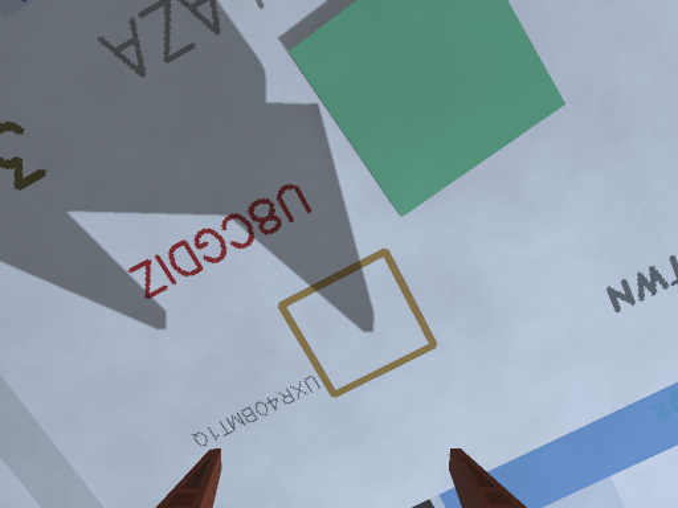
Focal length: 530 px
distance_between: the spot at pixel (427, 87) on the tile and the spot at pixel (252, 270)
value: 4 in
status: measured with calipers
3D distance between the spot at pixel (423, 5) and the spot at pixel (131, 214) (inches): 5.5
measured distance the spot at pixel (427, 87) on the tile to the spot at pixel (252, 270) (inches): 4
